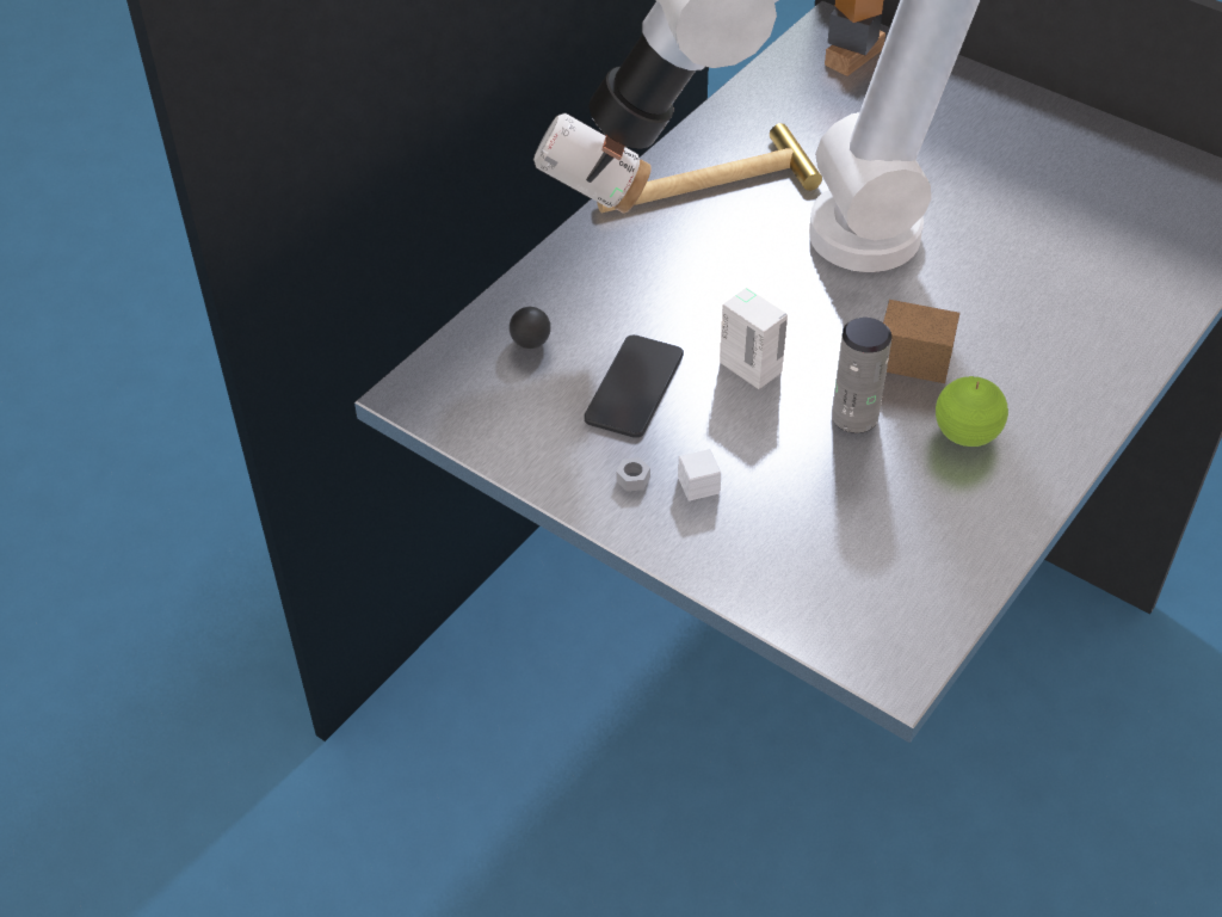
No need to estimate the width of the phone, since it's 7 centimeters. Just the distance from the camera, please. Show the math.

Real size = 7.0 cm (from the question)
Edge pixels: (608, 372), (661, 399)
Size in the image = sqrt((661 - 608)^2 + (399 - 372)^2) = 59 px
Focal length ≈ 1680 px
Depth = focal length * real size / size in the image = 1680 * 7.0 / 59 = 199.3 cm
